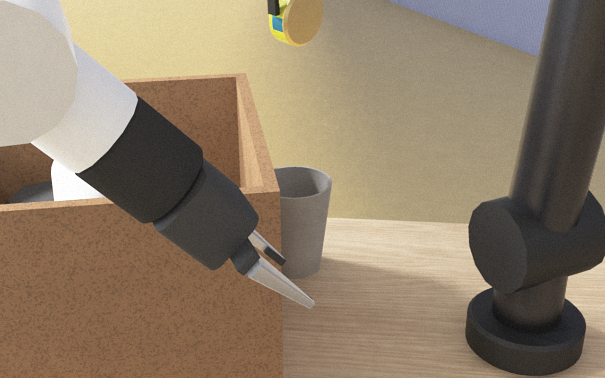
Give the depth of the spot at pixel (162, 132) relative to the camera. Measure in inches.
18.7 inches
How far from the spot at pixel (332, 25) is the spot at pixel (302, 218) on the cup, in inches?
141.9 inches
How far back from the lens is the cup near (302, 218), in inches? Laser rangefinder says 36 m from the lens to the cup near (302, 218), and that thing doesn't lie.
Roughly 36.2 inches. The 36 m figure must have the wrong number or unit.
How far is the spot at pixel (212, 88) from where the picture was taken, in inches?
36.6 inches
